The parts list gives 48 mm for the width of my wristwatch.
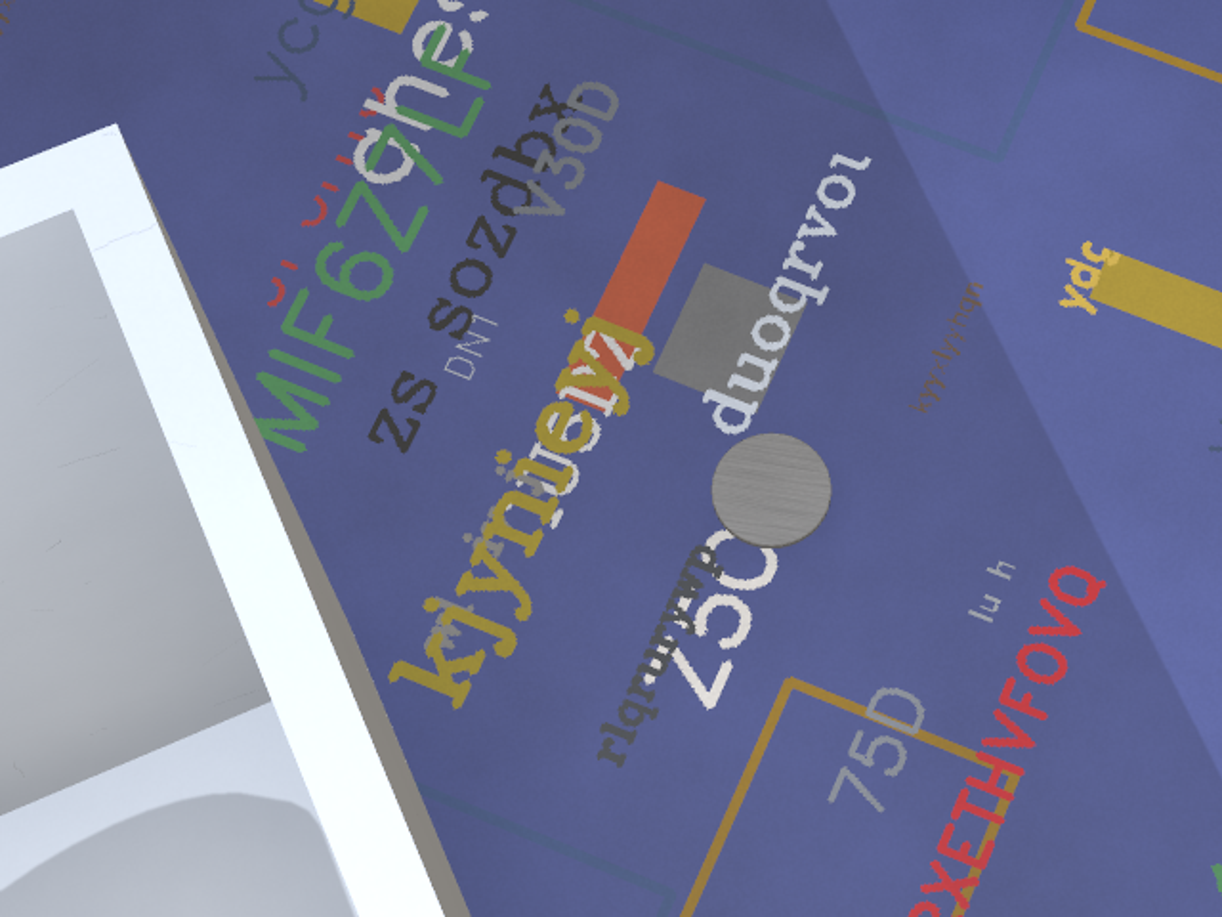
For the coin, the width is 23 mm.
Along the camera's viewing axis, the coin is 632 mm out.
